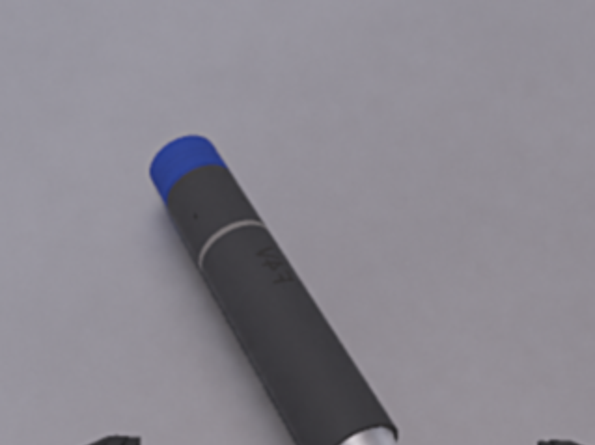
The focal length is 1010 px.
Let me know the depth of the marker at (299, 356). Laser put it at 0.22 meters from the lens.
0.22 meters
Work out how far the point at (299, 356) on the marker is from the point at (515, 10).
0.171 meters
